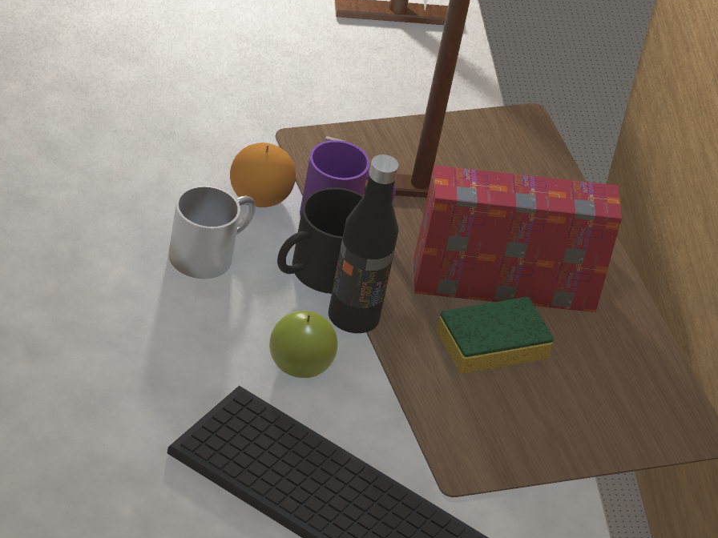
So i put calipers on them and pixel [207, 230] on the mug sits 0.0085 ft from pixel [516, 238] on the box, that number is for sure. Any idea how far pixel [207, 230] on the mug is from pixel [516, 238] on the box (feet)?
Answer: That 0.0085 ft doesn't fit this picture. I'd estimate 1.2 ft.
